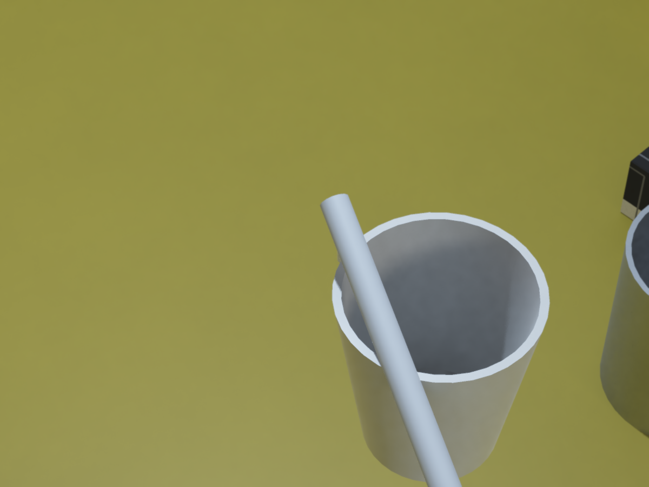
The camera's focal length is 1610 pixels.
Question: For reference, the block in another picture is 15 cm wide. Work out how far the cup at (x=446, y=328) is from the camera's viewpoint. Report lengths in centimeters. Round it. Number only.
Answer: 59

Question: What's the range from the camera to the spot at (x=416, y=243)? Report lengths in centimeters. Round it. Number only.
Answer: 56

